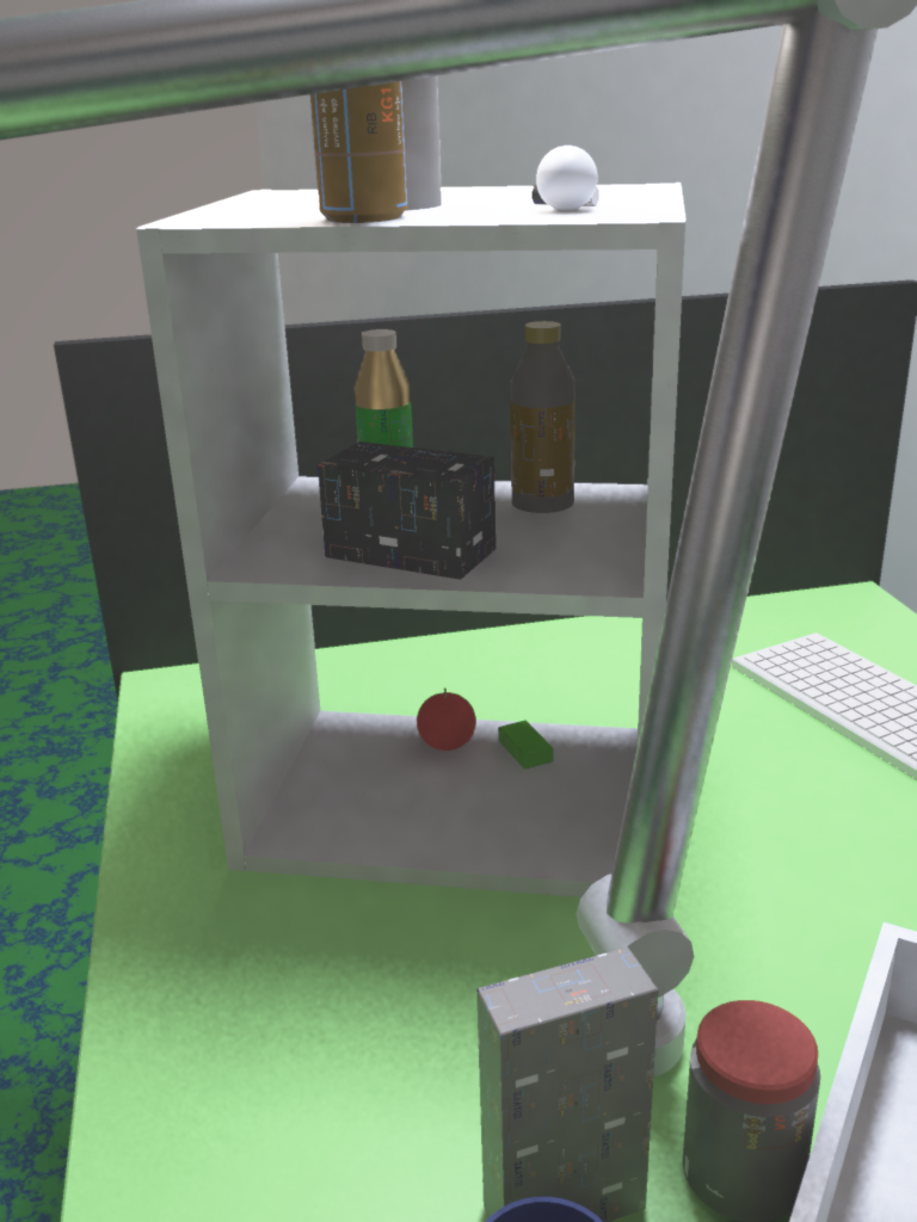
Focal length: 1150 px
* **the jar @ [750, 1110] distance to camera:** 66 centimetres
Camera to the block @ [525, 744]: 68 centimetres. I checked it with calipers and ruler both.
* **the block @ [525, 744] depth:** 68 centimetres
